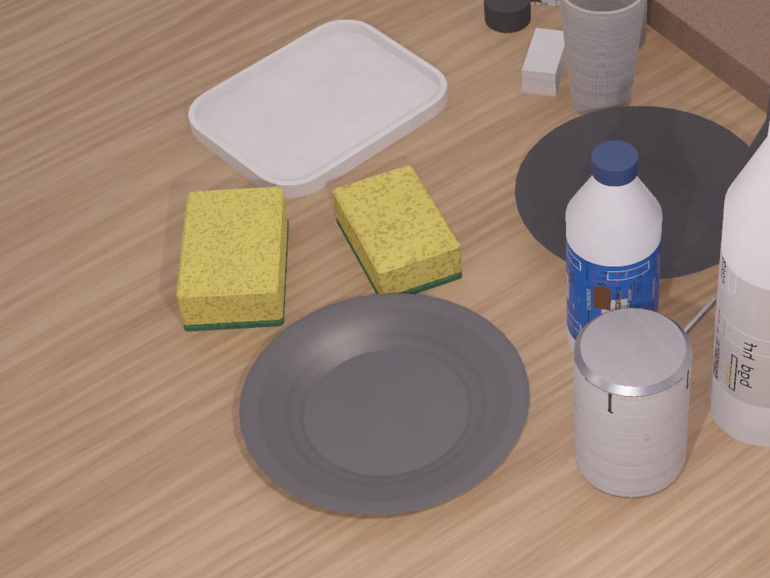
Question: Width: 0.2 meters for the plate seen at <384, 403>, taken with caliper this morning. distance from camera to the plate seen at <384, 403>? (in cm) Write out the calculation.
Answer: Physical span = 20.0 cm (as stated)
Endpoints: (239, 410), (529, 397)
Apparent span = sqrt((529 - 239)^2 + (410 - 397)^2) = 290 px
Focal length ≈ 1770 px
Distance from the camera = focal length * physical span / apparent span = 1770 * 20.0 / 290 = 122.1 cm
